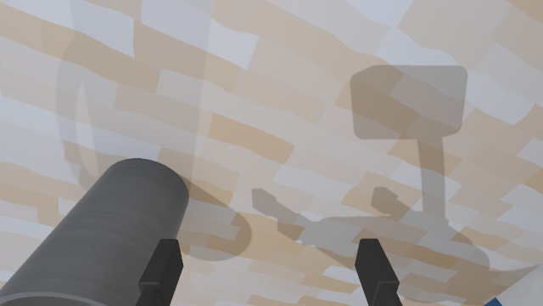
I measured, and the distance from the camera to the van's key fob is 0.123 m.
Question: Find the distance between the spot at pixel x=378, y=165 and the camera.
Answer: Depth: 0.2 m.

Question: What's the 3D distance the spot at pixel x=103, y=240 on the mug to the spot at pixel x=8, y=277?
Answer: roughly 0.219 m

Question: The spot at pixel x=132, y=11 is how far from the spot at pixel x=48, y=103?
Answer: I'd say 0.083 m.

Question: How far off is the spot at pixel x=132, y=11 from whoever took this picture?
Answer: The camera is 0.141 m from the spot at pixel x=132, y=11.

